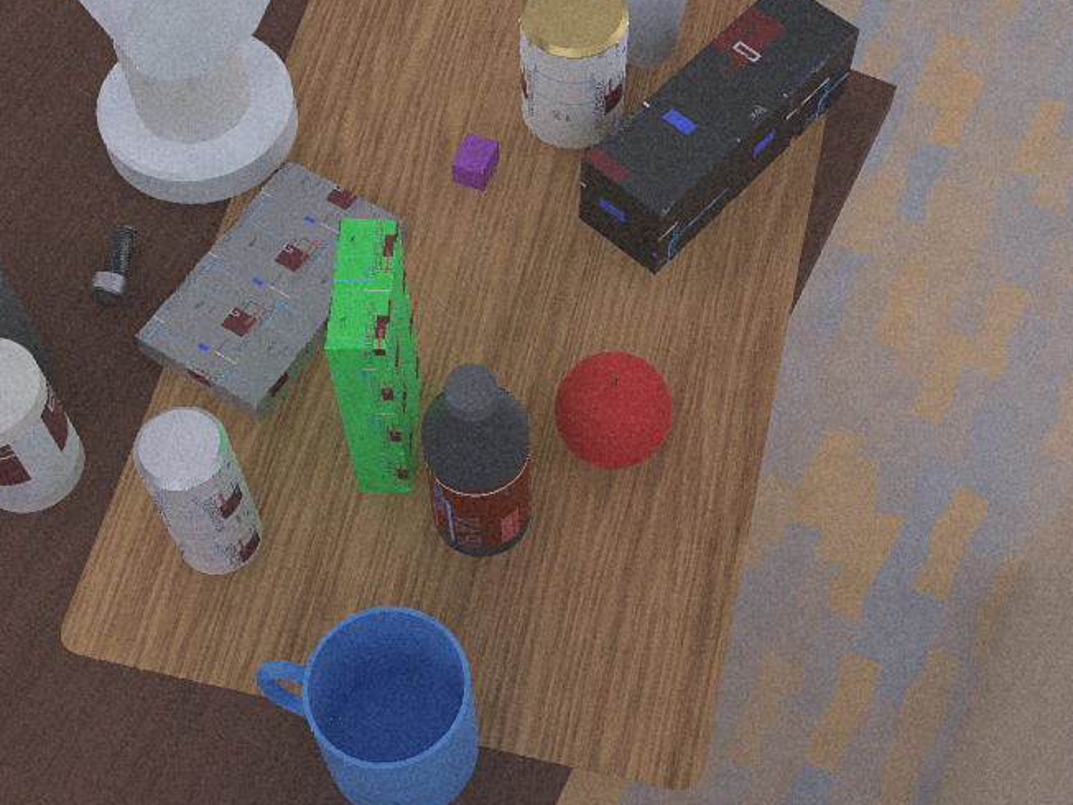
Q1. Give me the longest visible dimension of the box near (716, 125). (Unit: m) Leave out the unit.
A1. 0.227

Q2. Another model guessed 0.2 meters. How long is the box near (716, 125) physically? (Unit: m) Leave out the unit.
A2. 0.227

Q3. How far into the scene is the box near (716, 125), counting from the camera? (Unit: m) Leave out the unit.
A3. 1.1

